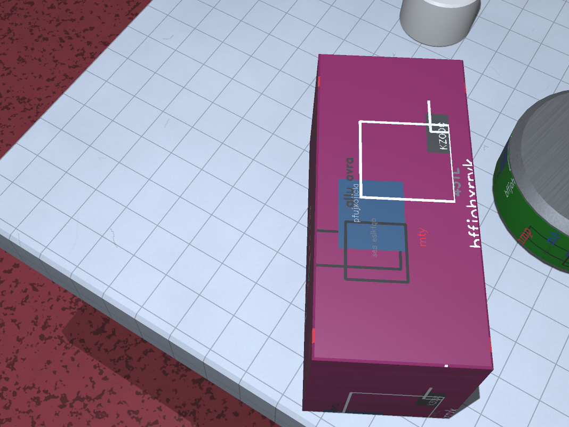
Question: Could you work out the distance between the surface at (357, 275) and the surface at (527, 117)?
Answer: The direct distance between the surface at (357, 275) and the surface at (527, 117) works out to 133mm.

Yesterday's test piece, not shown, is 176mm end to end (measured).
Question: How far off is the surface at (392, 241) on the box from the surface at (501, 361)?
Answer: The distance from the surface at (392, 241) on the box to the surface at (501, 361) is 91mm.

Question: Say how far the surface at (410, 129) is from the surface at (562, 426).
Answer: The direct distance between the surface at (410, 129) and the surface at (562, 426) works out to 137mm.

